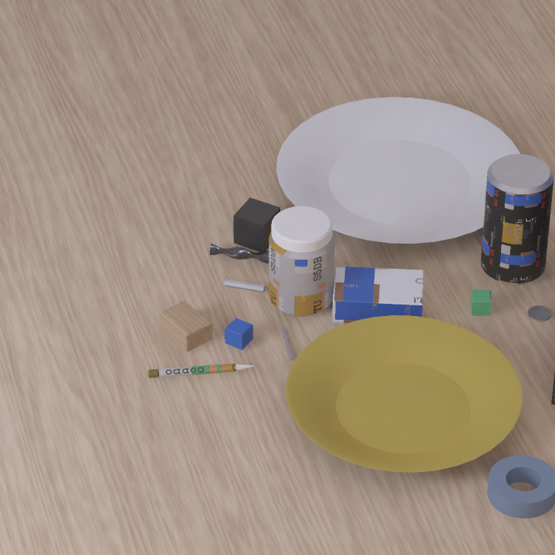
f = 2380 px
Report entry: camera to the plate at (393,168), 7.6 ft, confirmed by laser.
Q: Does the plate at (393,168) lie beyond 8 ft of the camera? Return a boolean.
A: False
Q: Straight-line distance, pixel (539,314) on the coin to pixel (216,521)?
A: 1.3 ft.
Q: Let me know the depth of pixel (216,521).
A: 6.4 ft.
